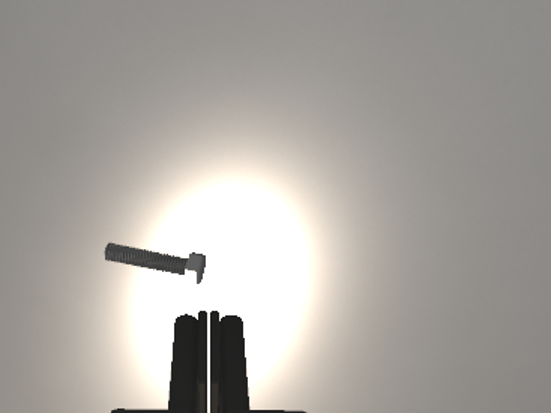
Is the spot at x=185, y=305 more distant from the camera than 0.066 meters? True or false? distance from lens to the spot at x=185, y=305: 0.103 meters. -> true
